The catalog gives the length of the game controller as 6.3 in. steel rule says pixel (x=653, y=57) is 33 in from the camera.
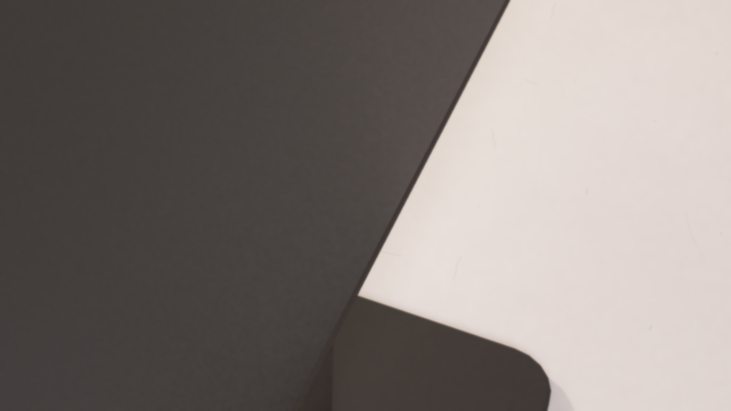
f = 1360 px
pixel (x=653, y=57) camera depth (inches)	33
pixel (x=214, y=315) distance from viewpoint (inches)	15.3
